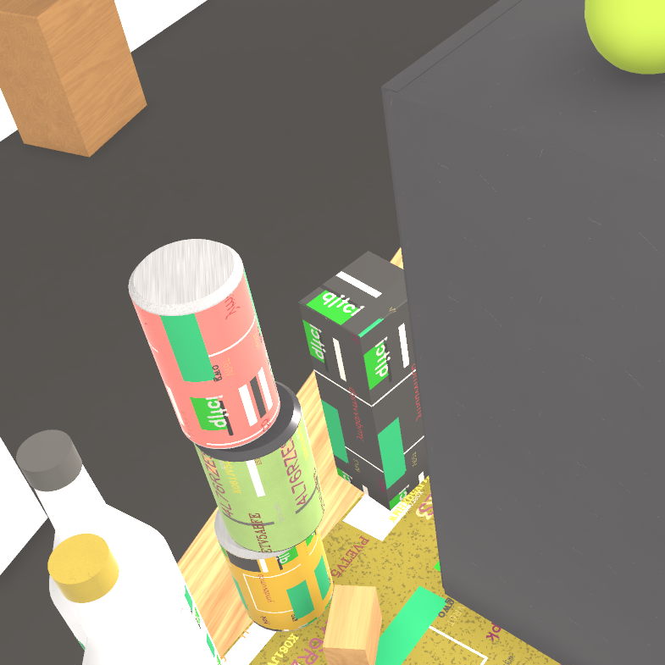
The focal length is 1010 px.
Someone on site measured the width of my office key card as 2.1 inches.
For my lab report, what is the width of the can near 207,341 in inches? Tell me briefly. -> About 2.5 inches.
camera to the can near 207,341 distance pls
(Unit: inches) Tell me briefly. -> 22.7 inches or so.
